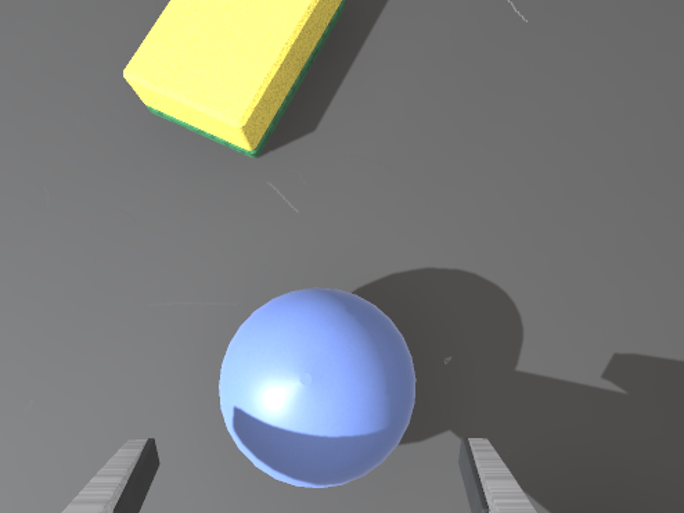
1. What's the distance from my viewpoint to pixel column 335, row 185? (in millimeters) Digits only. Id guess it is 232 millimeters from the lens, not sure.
231
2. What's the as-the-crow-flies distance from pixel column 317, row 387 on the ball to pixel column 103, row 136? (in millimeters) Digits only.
176
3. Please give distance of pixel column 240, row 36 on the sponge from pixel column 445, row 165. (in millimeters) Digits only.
104
